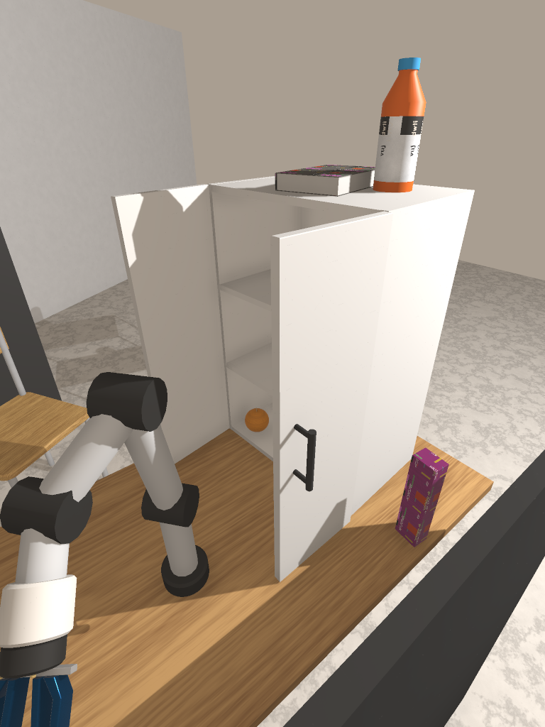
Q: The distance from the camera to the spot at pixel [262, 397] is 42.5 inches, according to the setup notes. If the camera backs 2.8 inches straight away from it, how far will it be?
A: 45.3 inches
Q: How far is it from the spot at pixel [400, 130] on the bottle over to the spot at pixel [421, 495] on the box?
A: ~23.1 inches
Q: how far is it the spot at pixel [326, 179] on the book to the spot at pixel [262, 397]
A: ~24.2 inches
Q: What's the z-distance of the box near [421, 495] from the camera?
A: ~27.1 inches
